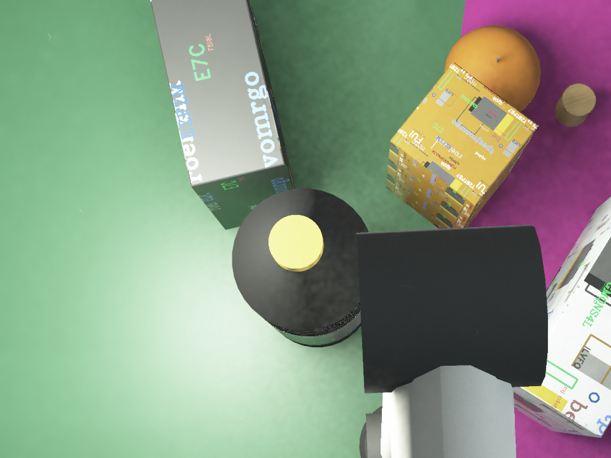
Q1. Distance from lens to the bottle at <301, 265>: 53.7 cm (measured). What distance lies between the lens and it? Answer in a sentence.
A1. The z-distance from the camera to the bottle at <301, 265> is 53.7 cm.

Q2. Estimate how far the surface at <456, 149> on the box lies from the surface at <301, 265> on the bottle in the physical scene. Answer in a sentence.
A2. In the real scene, the surface at <301, 265> on the bottle and the surface at <456, 149> on the box are separated by 14.6 cm, point to point.

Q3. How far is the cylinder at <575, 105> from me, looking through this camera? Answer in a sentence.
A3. The z-distance from the camera to the cylinder at <575, 105> is 75.9 cm.

